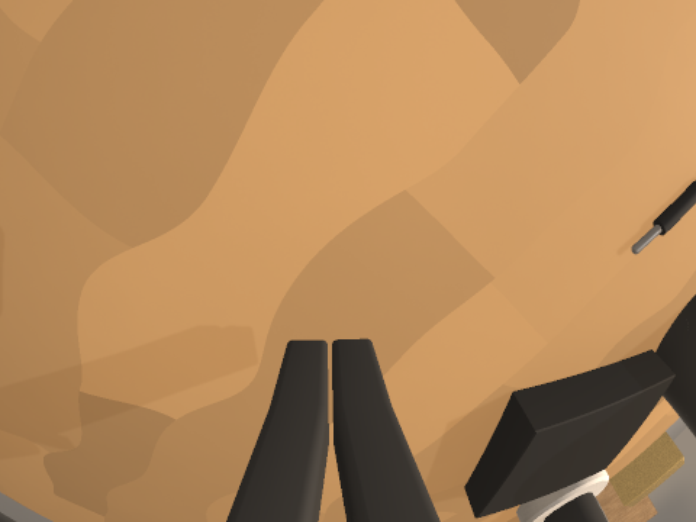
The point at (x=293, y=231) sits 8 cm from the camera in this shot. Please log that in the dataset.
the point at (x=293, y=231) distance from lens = 8 cm
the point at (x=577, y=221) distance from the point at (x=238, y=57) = 9.7 cm
